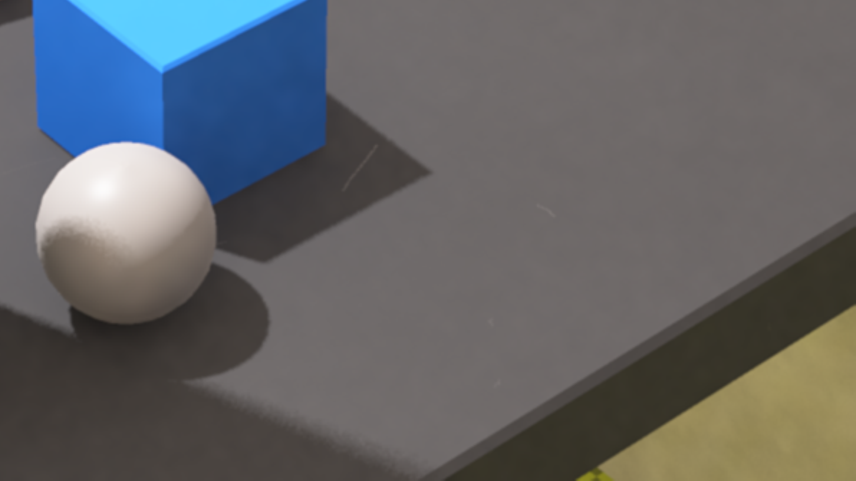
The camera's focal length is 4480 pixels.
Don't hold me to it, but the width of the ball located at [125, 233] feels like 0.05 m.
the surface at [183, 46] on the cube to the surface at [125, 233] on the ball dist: 0.05 m
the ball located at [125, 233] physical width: 0.04 m
